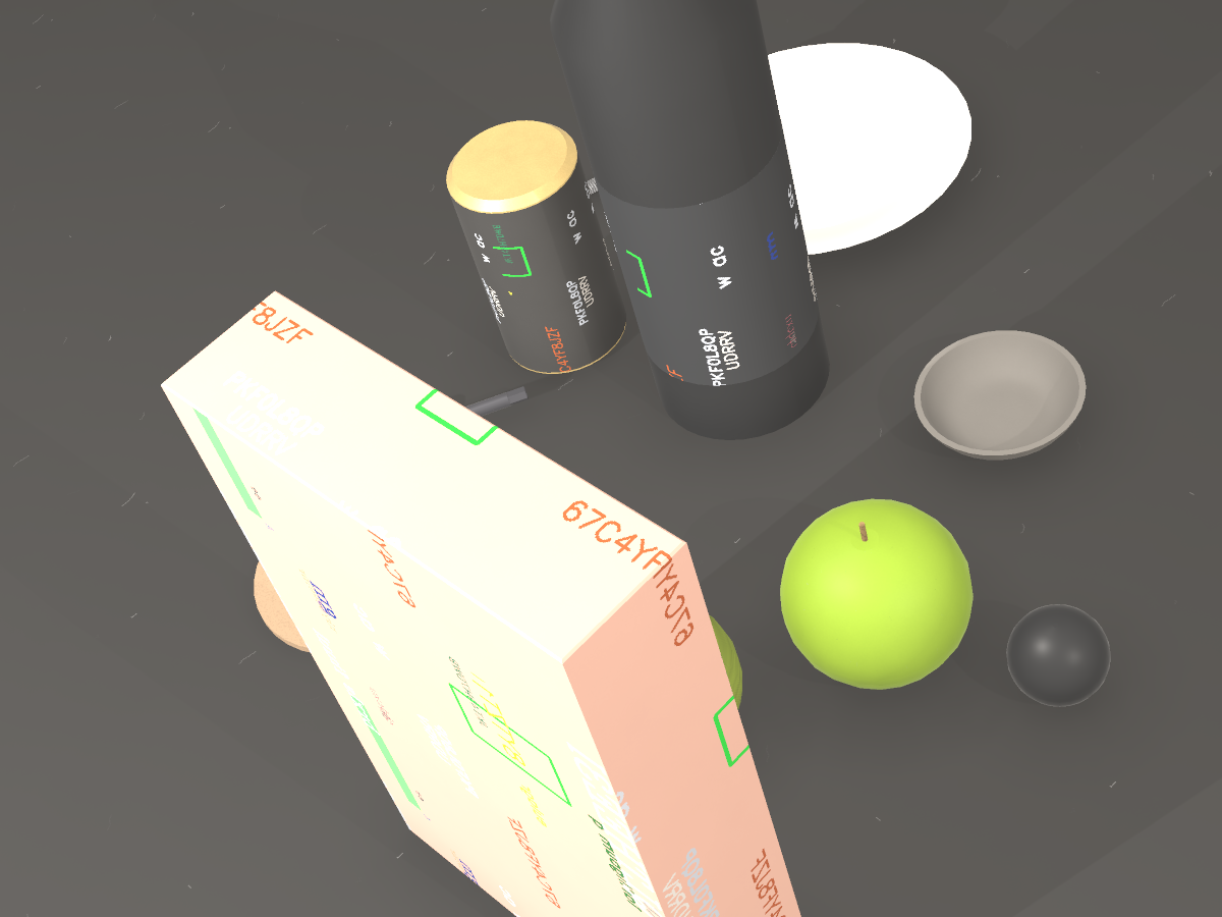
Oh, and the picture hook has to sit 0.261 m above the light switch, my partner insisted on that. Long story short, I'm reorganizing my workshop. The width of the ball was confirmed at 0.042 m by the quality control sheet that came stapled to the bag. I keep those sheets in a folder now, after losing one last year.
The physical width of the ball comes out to 0.042 m.
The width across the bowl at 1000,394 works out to 0.079 m.
